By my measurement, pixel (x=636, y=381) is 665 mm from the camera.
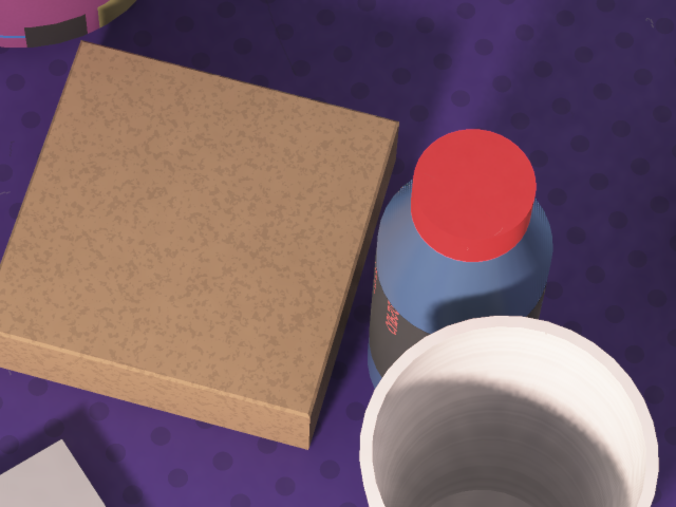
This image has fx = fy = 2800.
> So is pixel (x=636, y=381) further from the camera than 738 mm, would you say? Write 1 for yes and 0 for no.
0
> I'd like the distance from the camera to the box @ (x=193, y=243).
Around 653 mm
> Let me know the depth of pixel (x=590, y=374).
Around 588 mm
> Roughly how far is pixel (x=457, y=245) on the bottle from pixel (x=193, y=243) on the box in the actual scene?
Around 95 mm
